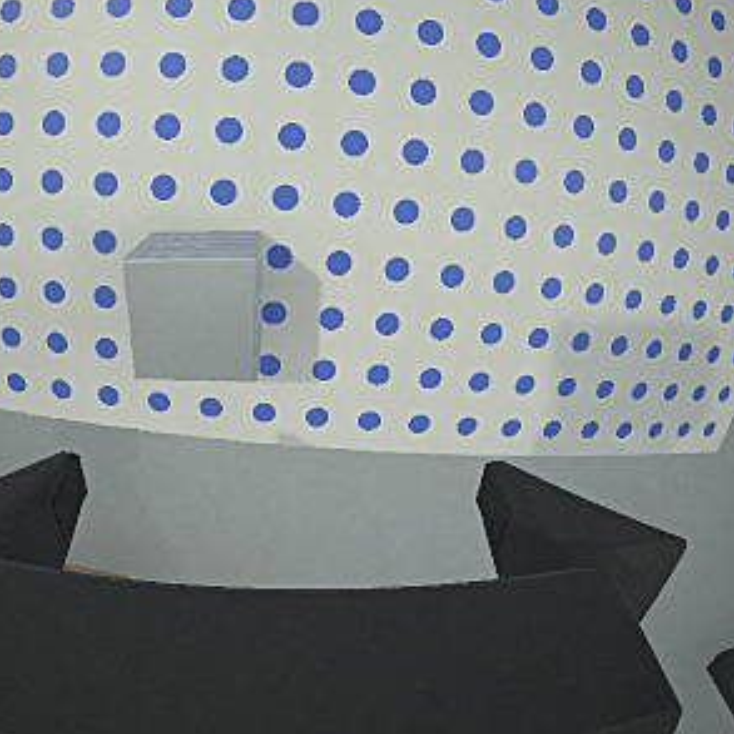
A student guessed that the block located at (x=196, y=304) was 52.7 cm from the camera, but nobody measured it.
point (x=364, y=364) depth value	23.5 cm
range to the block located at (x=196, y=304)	16.8 cm
